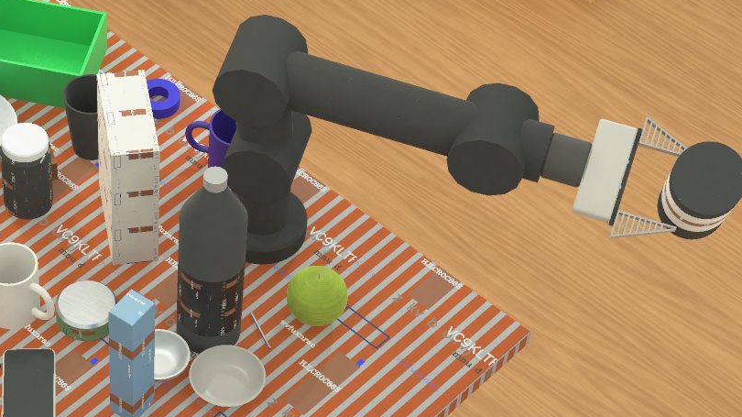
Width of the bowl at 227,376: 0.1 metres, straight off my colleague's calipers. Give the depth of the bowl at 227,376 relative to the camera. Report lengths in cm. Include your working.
Physical size = 10.0 cm (from the question)
Opposite edges: (189, 375), (265, 375)
Size in pixels = 265 - 189 = 76 px
Focal length ≈ 1980 px
Depth = focal length × physical size / size in pixels = 1980 × 10.0 / 76 = 260.5 cm
